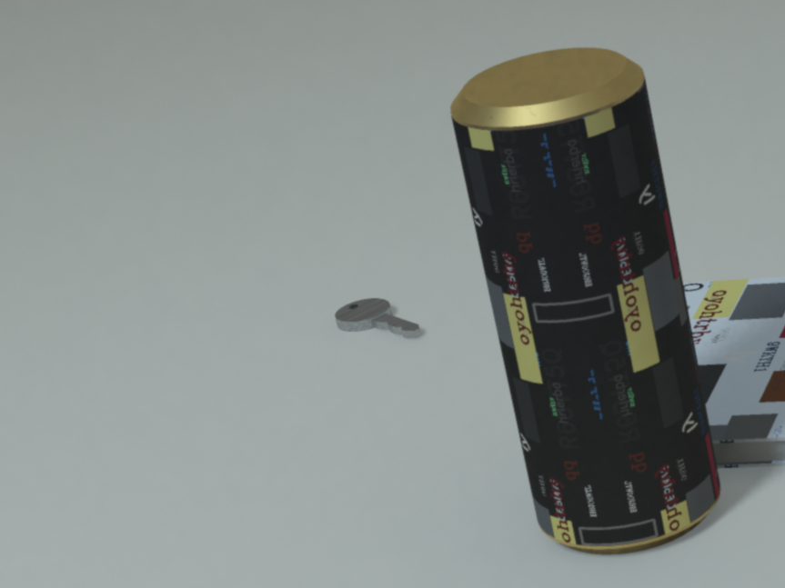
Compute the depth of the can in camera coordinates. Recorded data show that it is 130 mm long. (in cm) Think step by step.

Actual span = 13.0 cm, as given
Edge pixels: (539, 53), (639, 551)
Span in pixels = √((639 − 539)² + (551 − 53)²) = 508 px
Focal length ≈ 2810 px
Depth = focal length × actual span ÷ span in pixels = 2810 × 13.0 ÷ 508 = 71.9 cm
